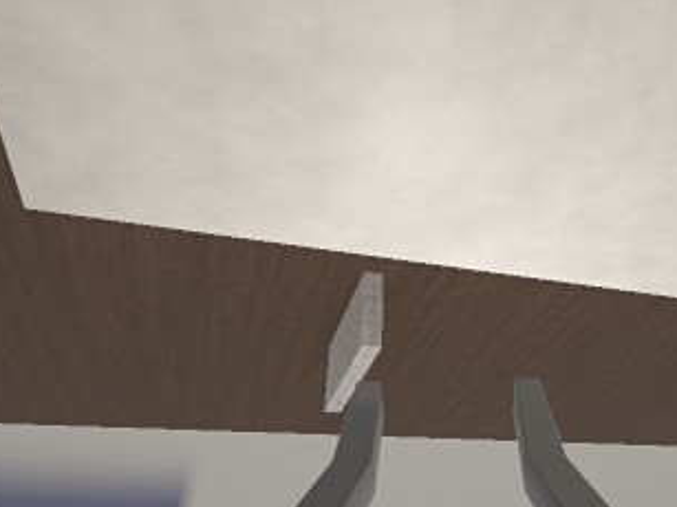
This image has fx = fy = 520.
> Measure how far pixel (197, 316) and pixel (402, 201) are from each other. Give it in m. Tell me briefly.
Going straight from pixel (197, 316) to pixel (402, 201) covers 2.485 m.
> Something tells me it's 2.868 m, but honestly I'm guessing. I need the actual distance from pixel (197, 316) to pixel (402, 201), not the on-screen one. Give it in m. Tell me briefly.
Pixel (197, 316) and pixel (402, 201) are 2.485 m apart.
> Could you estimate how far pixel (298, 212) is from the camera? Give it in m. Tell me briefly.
The depth of pixel (298, 212) is 0.537 m.
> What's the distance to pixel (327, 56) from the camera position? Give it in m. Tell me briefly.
The range from the camera to pixel (327, 56) is 0.374 m.
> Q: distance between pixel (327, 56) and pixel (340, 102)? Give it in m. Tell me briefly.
Between pixel (327, 56) and pixel (340, 102), the distance is 0.045 m.
